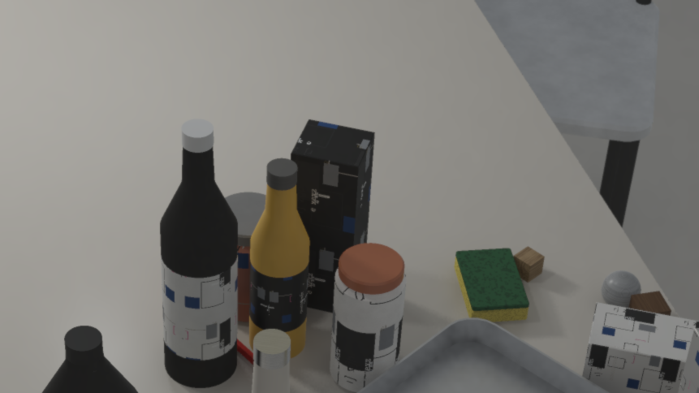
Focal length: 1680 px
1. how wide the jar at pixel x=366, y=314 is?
about 7 cm
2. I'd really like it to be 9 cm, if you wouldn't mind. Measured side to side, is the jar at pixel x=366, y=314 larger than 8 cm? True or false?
false
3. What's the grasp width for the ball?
about 4 cm
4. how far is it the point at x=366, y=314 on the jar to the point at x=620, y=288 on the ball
about 32 cm
